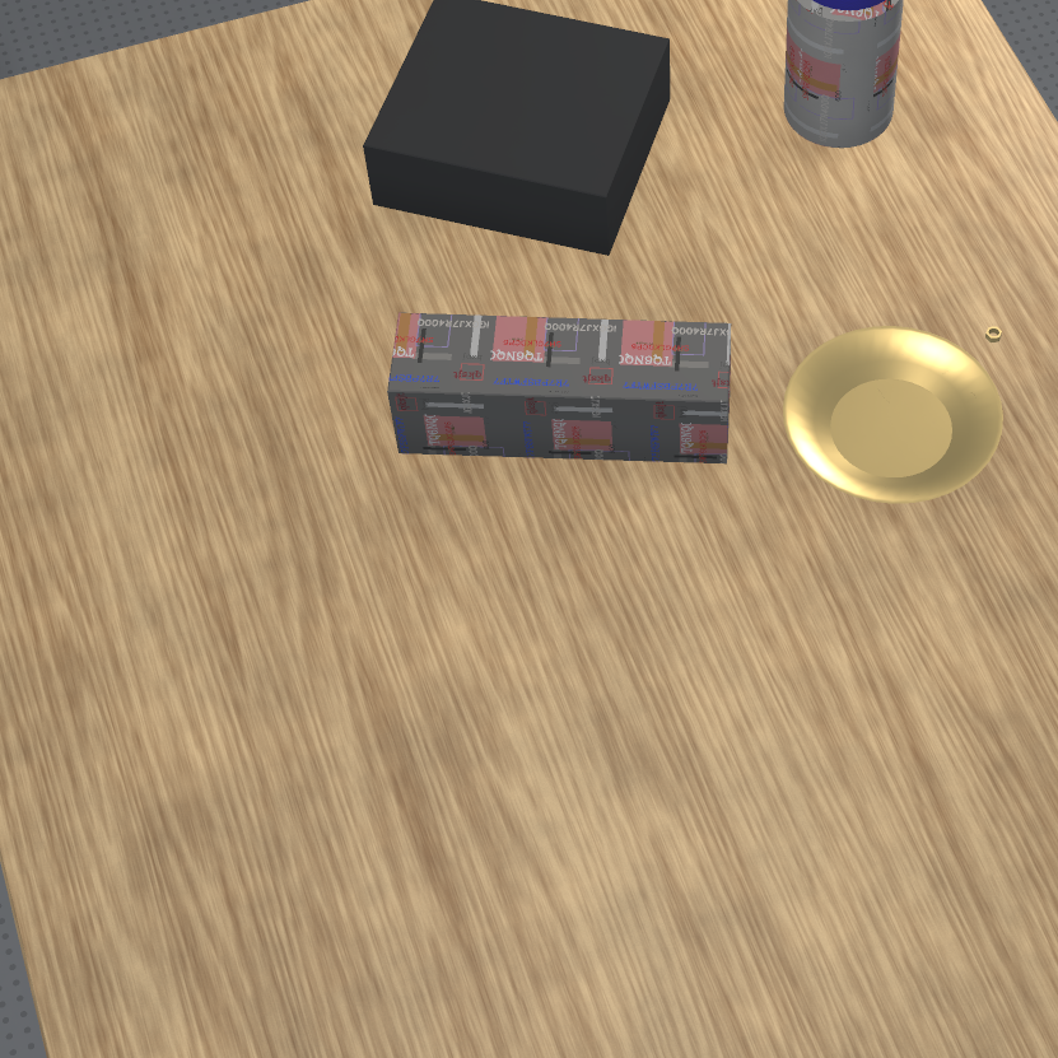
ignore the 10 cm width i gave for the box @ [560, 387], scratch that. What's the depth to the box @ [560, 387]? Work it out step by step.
Actual span ≈ 8.9 cm
Endpoints: (556, 457), (561, 318)
Span in the image = √((561 - 556)² + (457 - 318)²) = 139 px
Focal length ≈ 2400 px
Depth = focal length · actual span / span in the image = 2400 · 8.9 / 139 = 153.7 cm
